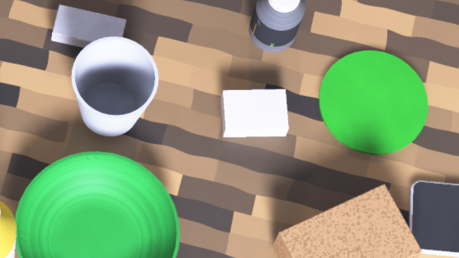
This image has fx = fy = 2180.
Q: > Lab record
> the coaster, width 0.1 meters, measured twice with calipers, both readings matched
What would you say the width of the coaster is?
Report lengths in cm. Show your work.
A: Actual size = 10.0 cm (as stated)
So the width is 10.0 cm.
